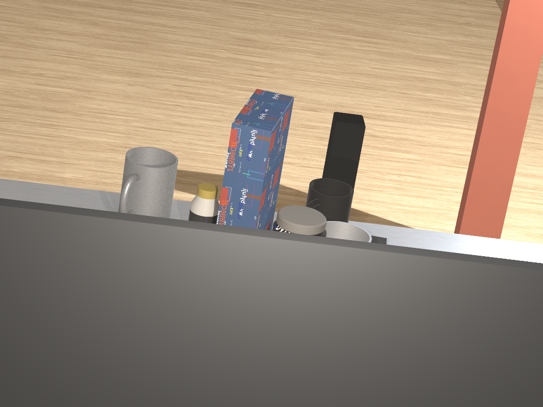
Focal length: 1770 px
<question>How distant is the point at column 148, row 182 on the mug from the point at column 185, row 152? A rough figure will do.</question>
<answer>2 m</answer>
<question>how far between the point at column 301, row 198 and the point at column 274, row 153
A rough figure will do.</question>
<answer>2 m</answer>
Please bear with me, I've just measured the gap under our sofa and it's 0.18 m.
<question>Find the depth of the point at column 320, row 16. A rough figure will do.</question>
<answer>5.9 m</answer>
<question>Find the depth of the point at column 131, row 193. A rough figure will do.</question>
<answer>2.7 m</answer>
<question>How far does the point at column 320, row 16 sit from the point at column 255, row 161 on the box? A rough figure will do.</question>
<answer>3.5 m</answer>
